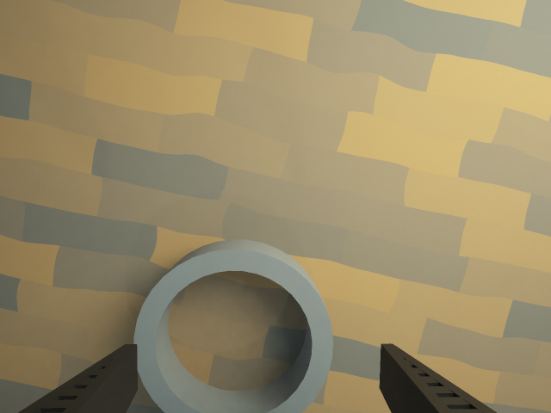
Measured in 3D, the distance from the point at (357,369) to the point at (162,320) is 11.1 centimeters.
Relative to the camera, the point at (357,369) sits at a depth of 21.4 centimeters.
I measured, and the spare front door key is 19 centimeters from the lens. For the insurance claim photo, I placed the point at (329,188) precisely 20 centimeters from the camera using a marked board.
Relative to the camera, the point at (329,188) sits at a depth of 20 centimeters.
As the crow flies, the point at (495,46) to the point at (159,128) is 17.6 centimeters.
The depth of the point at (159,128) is 19.4 centimeters.
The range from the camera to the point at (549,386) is 21.6 centimeters.
